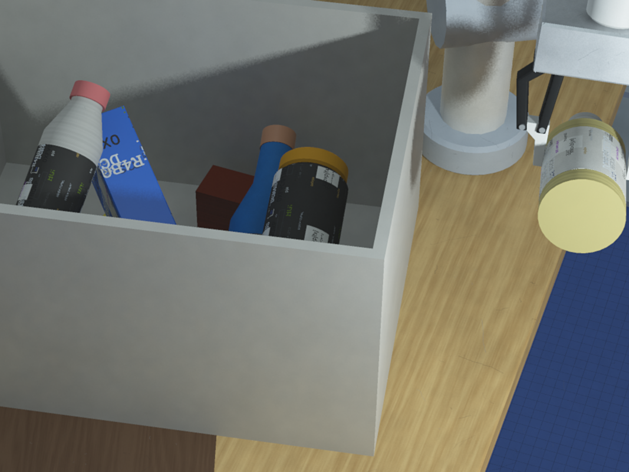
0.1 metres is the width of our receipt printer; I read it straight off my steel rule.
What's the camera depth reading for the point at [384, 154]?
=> 1.55 metres
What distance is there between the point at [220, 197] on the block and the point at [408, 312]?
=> 0.19 metres
